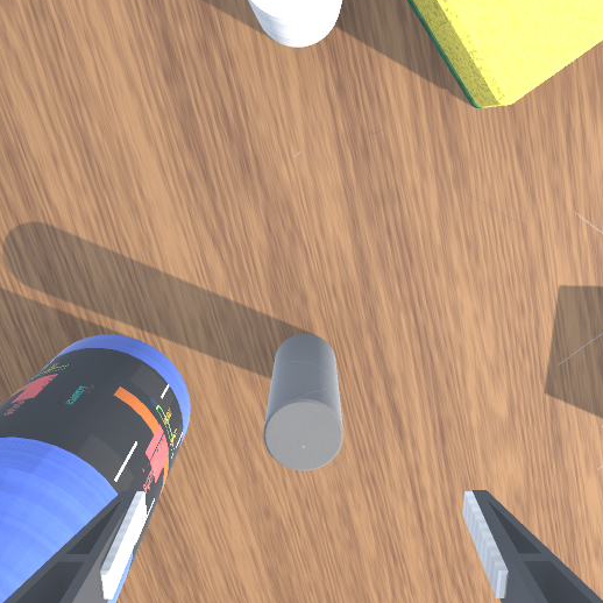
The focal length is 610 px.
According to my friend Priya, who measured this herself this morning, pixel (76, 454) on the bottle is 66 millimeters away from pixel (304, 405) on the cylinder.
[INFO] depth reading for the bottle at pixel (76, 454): 168 millimeters
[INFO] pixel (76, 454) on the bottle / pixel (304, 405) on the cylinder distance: 66 millimeters
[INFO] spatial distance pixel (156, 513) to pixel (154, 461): 84 millimeters
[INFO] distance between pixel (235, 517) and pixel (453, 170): 173 millimeters
